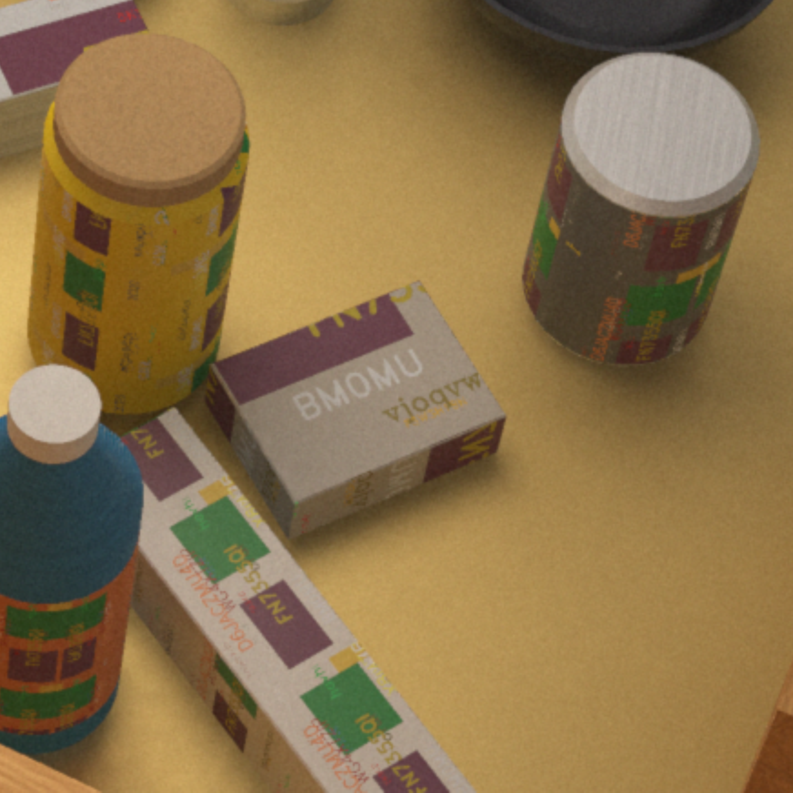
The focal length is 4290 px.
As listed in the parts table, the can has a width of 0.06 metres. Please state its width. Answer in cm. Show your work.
Physical size = 6.0 cm (from the question)
There's nothing to calculate: the width is 6.0 cm.
